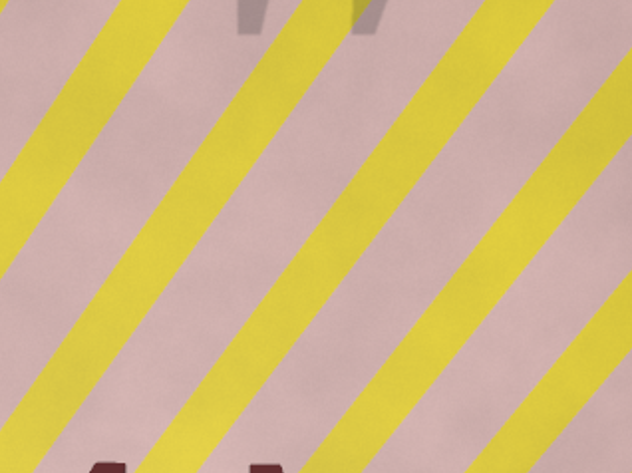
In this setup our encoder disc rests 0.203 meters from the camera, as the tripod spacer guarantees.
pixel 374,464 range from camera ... 0.248 meters
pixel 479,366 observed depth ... 0.246 meters
